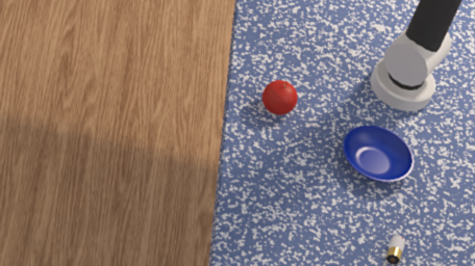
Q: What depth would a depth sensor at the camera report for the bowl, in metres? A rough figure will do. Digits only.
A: 4.4
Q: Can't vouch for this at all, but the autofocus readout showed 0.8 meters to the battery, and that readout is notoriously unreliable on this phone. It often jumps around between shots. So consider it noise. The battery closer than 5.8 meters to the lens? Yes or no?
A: Yes
